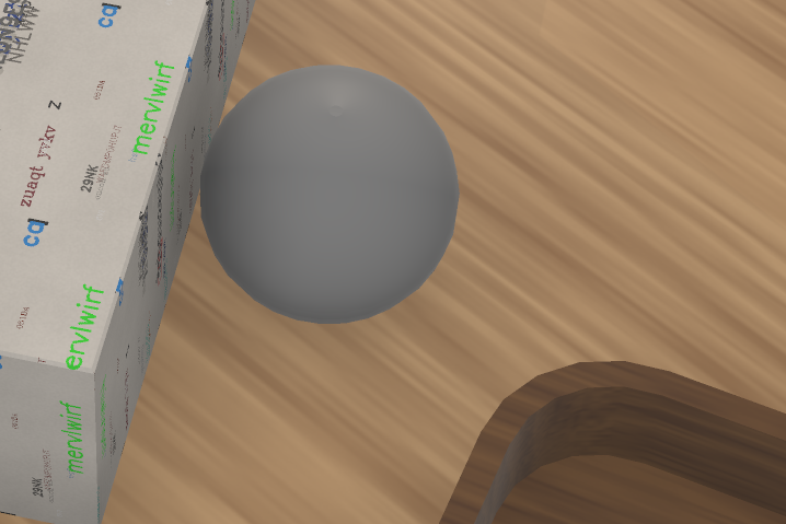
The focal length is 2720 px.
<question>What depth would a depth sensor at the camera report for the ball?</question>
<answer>I'd estimate 66.8 cm.</answer>
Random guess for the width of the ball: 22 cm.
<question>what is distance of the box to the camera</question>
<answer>66.4 cm from the camera.</answer>
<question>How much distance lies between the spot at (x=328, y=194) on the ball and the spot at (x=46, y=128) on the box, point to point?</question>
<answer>It's about 7.1 cm.</answer>
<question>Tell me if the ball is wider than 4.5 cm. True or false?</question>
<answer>true</answer>
